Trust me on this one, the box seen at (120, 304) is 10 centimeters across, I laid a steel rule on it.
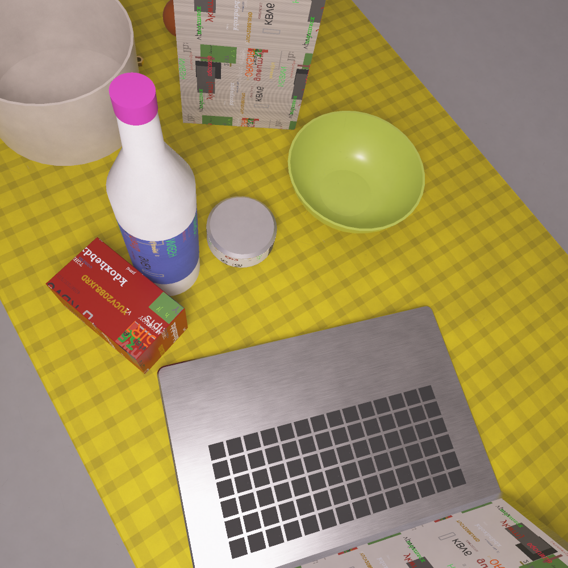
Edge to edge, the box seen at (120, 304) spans 10 centimeters.
